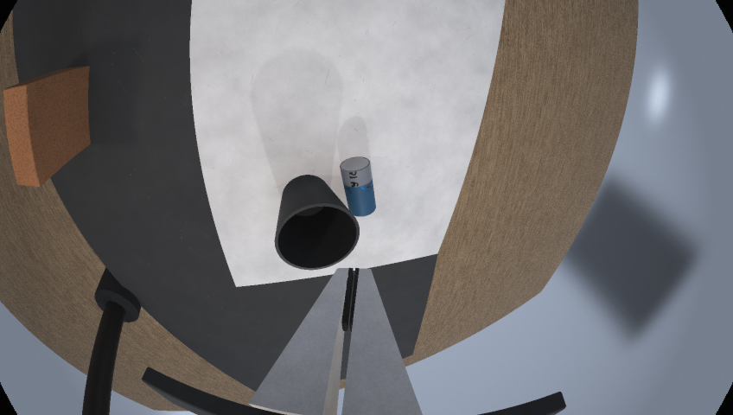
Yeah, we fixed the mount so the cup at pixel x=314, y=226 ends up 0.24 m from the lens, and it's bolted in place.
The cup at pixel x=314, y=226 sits 0.24 m from the camera.
